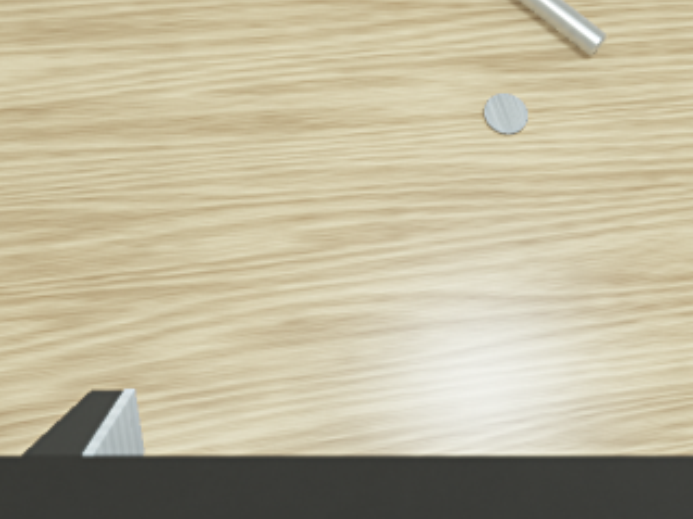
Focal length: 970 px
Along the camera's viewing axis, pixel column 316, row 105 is 401 mm out.
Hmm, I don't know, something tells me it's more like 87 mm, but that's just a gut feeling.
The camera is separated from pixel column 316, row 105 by 401 mm.
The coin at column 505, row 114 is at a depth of 404 mm.
